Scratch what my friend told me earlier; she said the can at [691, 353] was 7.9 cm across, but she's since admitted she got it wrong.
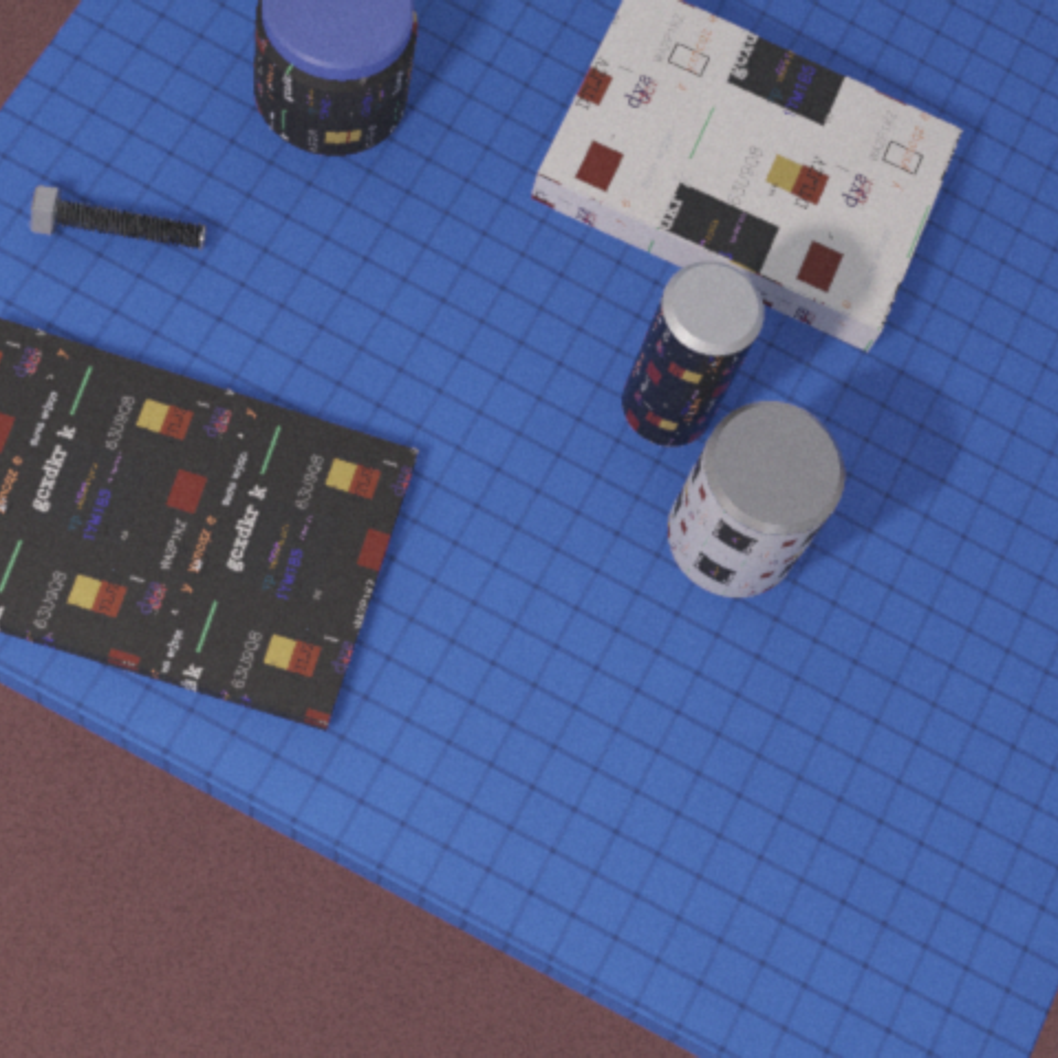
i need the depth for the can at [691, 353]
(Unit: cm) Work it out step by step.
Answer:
True span ≈ 5.0 cm
Edge pixels: (647, 335), (736, 373)
Span in pixels = √((736 - 647)² + (373 - 335)²) = 97 px
Focal length ≈ 2240 px
Distance = focal length × true span / span in pixels = 2240 × 5.0 / 97 = 115.5 cm
